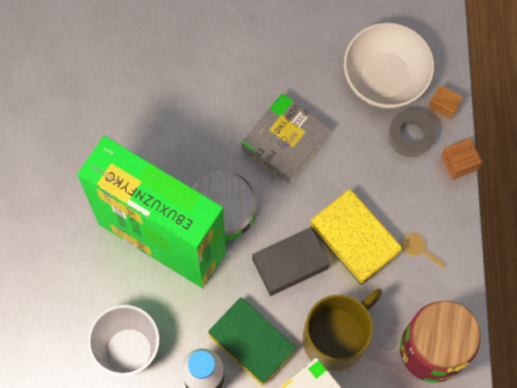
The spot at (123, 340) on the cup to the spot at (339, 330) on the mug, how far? I get 27 cm.
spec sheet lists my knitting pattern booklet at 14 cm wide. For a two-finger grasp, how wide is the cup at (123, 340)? 8 cm
